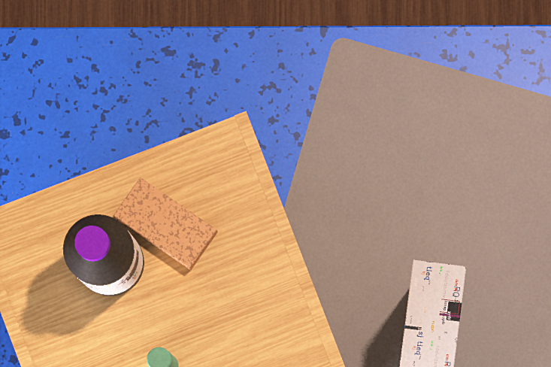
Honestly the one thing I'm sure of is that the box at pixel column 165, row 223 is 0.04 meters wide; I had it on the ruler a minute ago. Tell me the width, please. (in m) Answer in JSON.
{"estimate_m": 0.04}

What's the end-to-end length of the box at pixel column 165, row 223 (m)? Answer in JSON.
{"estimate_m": 0.08}

